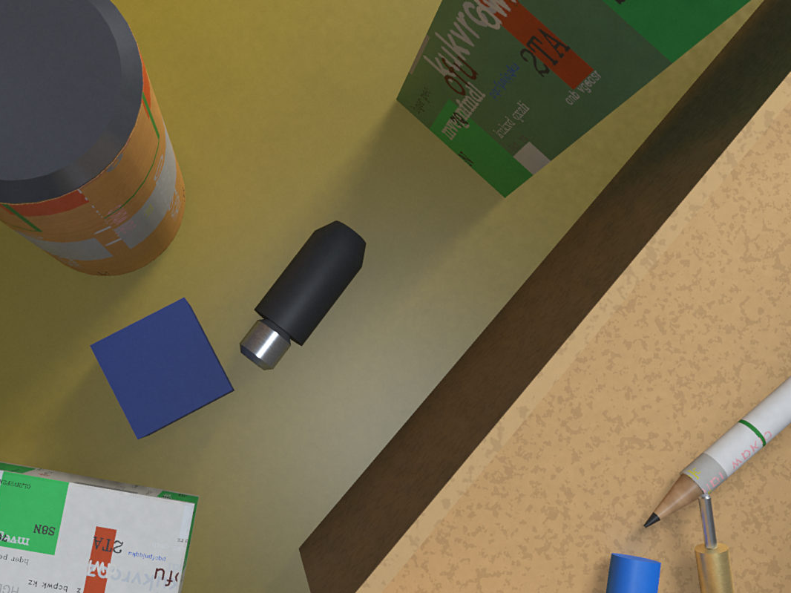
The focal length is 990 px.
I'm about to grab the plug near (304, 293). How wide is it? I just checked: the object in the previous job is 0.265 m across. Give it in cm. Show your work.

Depth ≈ 32.4 cm
Edge pixels: (279, 277), (326, 313)
Apparent span = √((326 − 279)² + (313 − 277)²) = 59 px
Physical span = depth × apparent span / focal length = 32.4 × 59 / 990 = 1.9 cm
